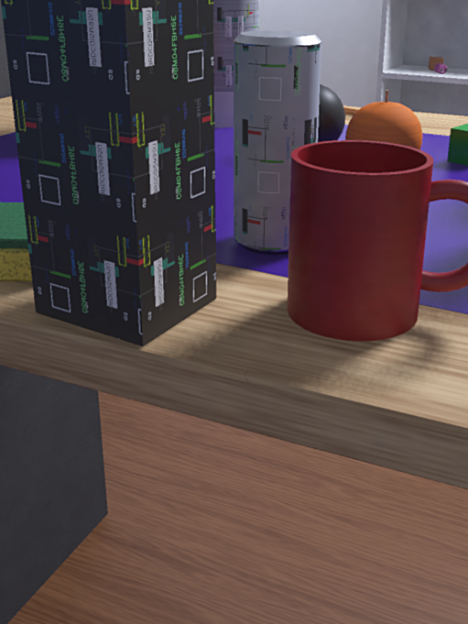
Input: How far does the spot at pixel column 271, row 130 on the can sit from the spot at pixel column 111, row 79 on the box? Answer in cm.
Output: 14.3
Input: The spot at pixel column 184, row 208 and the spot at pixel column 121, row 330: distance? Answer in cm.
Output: 6.7
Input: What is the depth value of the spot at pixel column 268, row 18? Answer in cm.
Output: 328
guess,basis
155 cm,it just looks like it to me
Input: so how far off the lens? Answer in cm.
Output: 328
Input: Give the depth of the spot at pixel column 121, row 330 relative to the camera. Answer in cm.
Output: 36.7
